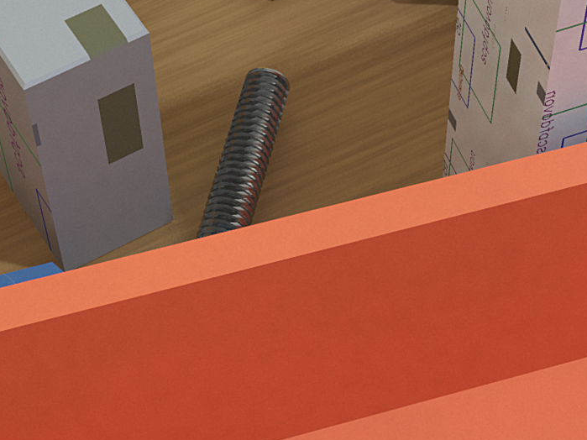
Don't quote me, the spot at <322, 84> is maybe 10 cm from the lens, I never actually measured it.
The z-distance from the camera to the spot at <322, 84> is 45 cm.
